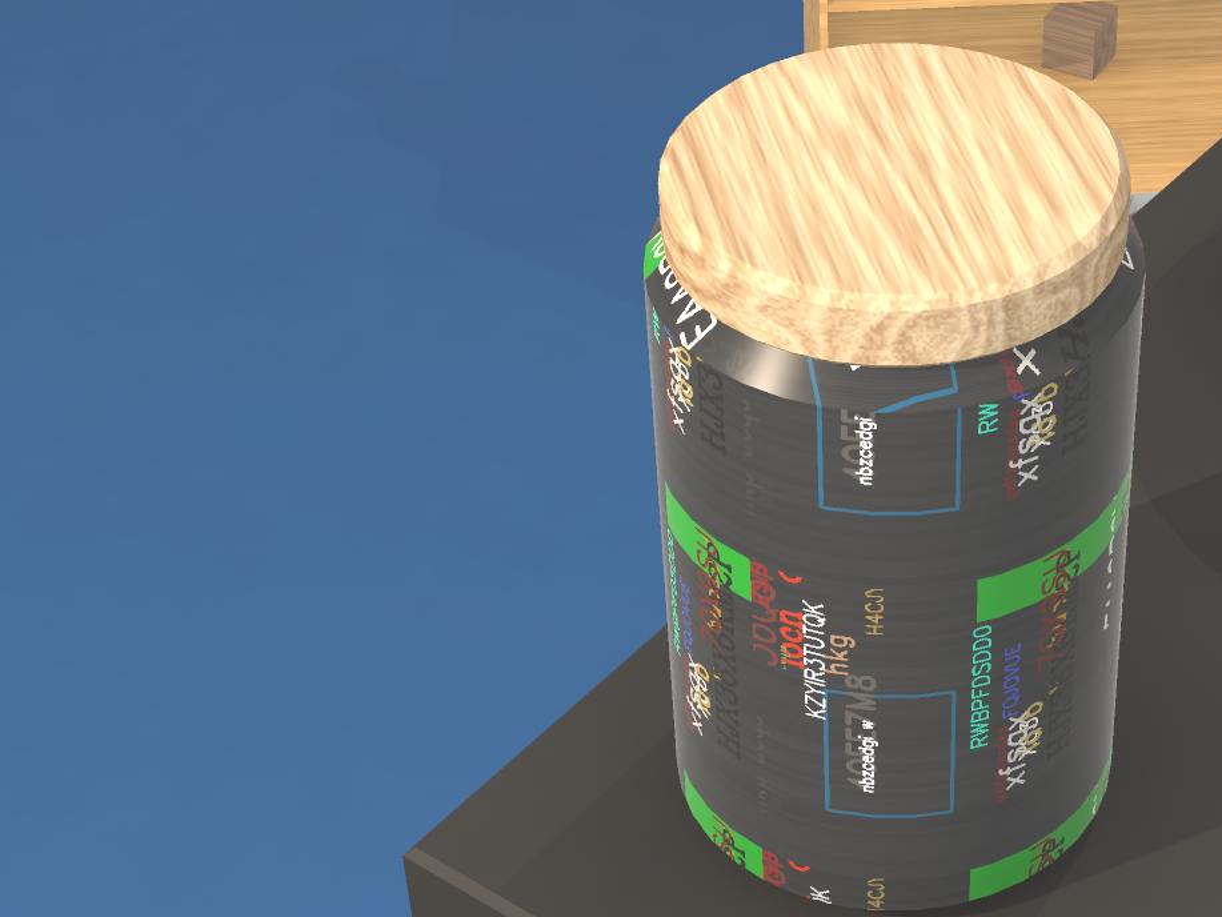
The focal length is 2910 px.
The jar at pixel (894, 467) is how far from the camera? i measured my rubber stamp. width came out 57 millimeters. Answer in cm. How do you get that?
Actual size ≈ 8.5 cm
Edge pixels: (657, 476), (1130, 476)
Size in the image = 1130 - 657 = 473 px
Depth = focal length * actual size / size in the image = 2910 * 8.5 / 473 = 52.3 cm
